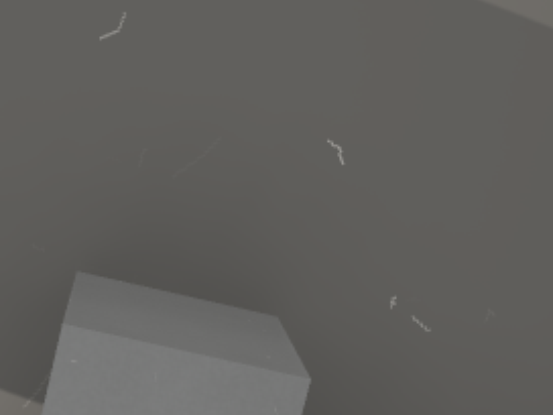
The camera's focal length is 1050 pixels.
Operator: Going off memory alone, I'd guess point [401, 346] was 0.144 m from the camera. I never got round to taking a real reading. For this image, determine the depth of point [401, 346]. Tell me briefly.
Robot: The camera is 0.2 m from point [401, 346].
